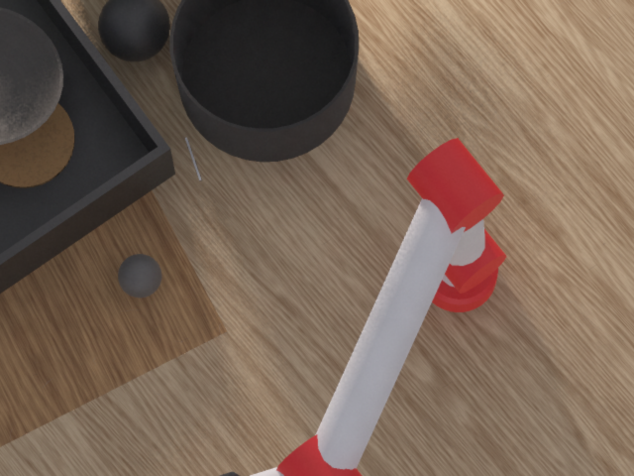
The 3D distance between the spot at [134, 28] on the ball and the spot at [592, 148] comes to 0.44 m.
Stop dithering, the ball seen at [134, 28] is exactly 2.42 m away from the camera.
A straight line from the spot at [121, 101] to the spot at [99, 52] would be 0.09 m long.
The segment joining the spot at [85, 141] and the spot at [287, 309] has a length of 0.25 m.
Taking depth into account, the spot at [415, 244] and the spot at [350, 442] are 0.17 m apart.
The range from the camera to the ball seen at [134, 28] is 2.42 m.
